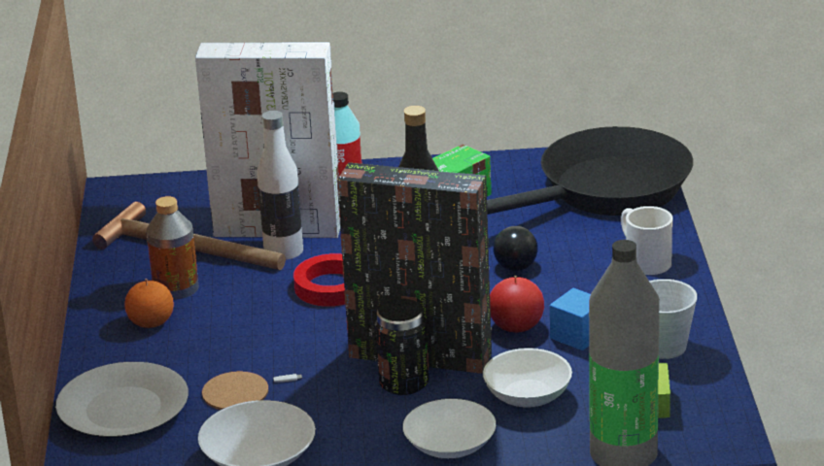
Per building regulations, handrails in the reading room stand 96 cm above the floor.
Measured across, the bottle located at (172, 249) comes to 7 cm.
